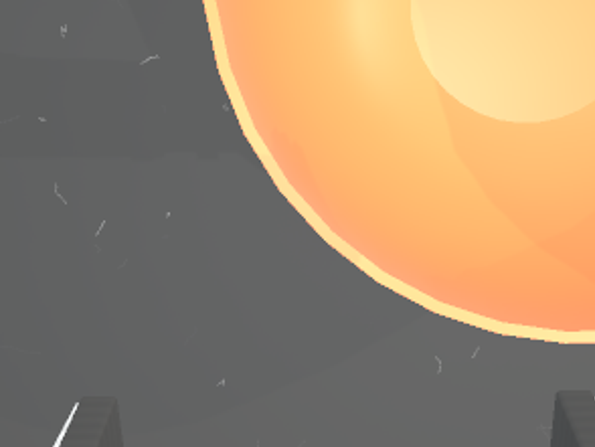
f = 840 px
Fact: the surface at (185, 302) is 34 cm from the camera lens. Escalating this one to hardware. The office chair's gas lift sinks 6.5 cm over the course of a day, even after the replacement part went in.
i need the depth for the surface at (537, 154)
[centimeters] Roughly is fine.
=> 32 cm
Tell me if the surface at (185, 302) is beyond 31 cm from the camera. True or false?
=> True
